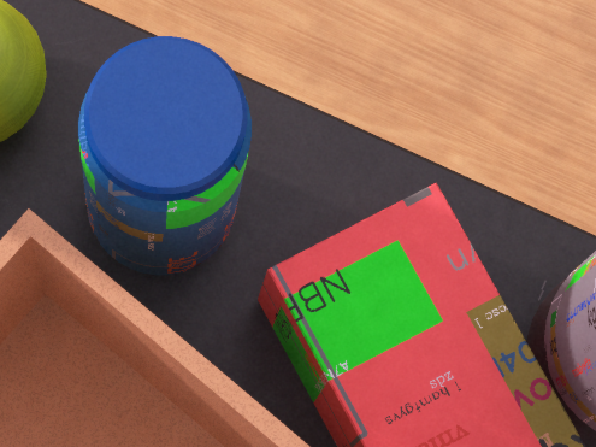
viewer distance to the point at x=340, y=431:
808 mm
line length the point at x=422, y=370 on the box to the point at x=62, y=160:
196 mm
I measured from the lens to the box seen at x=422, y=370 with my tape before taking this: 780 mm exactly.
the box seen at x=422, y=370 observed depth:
780 mm
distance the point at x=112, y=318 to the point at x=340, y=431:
120 mm
